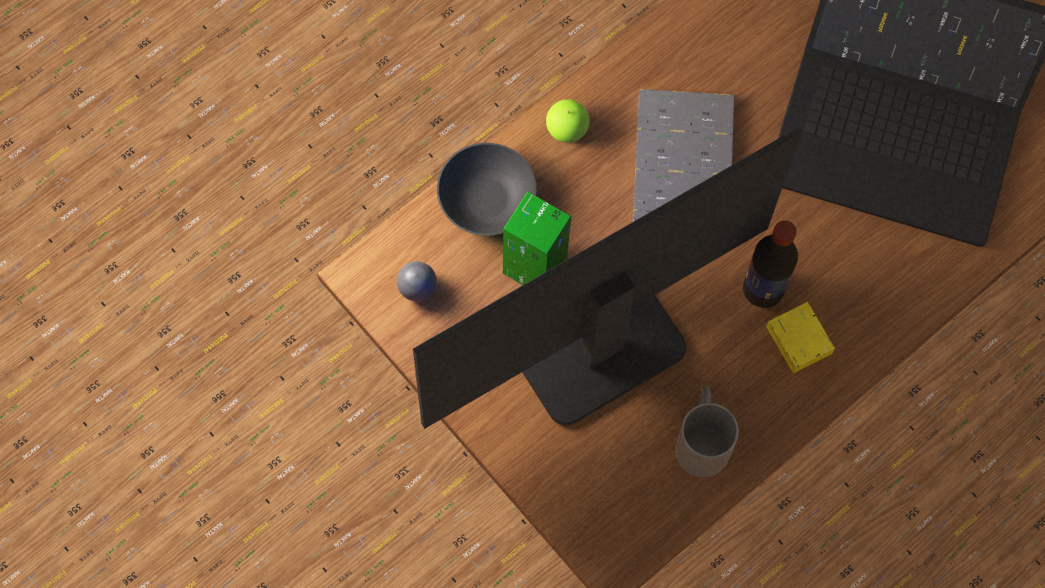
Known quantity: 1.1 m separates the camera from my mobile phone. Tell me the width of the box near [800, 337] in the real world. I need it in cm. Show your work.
Distance from the camera ≈ 295.4 cm
Endpoints: (779, 349), (821, 325)
Apparent size = √((821 − 779)² + (349 − 325)²) = 48 px
Focal length ≈ 2110 px
Real size = distance from the camera × apparent size / focal length = 295.4 × 48 / 2110 = 6.7 cm
